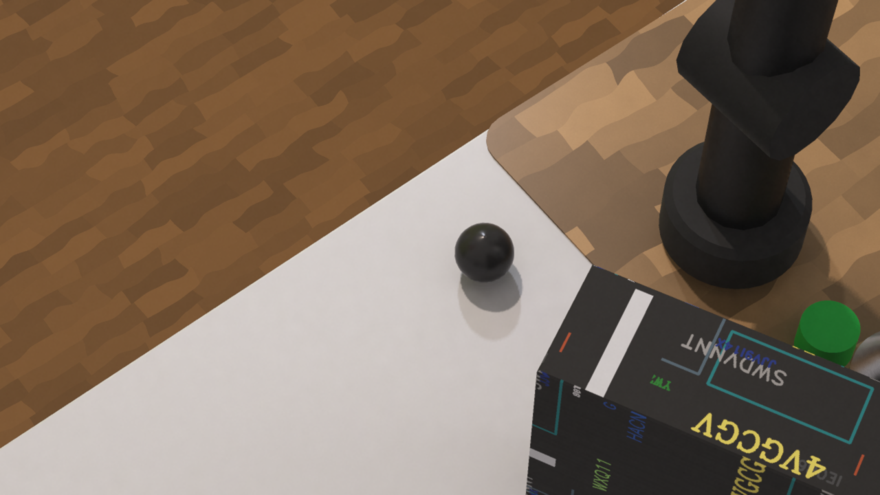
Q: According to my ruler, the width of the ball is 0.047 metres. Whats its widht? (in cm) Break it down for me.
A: Physical size ≈ 4.7 cm (given)
Answer: 4.7 cm
